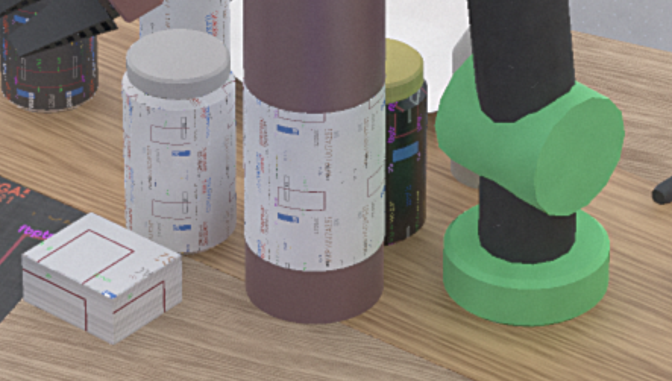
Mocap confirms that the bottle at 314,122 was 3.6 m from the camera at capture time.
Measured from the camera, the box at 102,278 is 3.7 m away.
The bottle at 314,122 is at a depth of 3.6 m.
